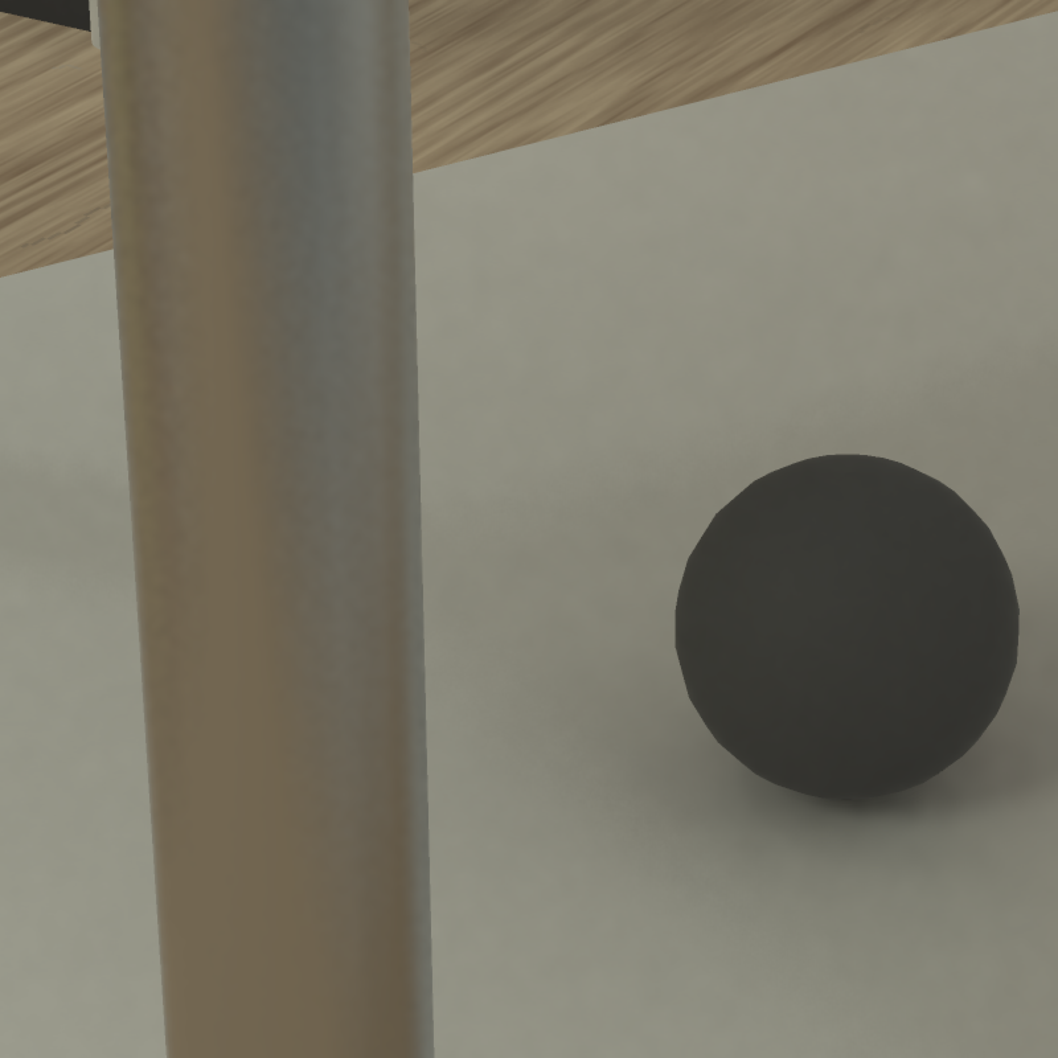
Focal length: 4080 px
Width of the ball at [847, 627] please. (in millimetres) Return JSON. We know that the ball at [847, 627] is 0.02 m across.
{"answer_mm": 20}
